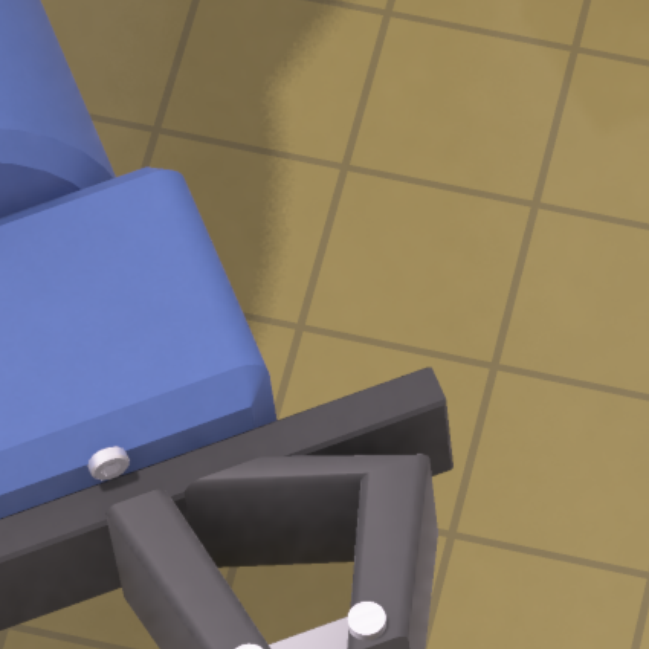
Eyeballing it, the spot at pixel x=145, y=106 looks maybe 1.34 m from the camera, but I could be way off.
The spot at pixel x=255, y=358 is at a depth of 0.63 m.
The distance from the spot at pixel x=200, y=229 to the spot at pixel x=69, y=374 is 0.03 m.
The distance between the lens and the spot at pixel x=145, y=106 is 0.89 m.
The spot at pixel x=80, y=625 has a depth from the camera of 0.83 m.
